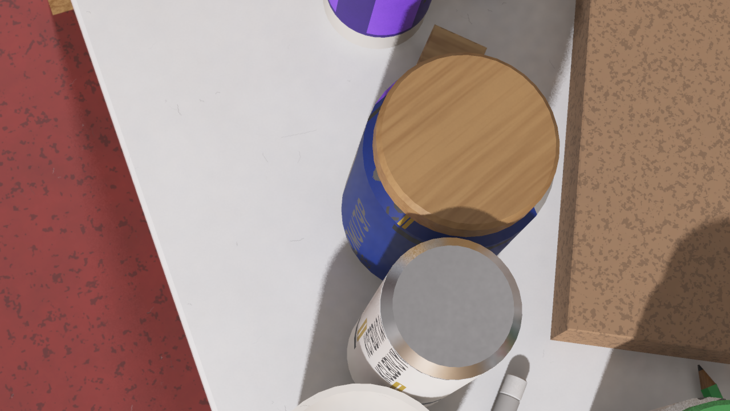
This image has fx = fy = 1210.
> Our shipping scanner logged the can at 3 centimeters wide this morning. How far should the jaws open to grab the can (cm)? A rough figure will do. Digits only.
3
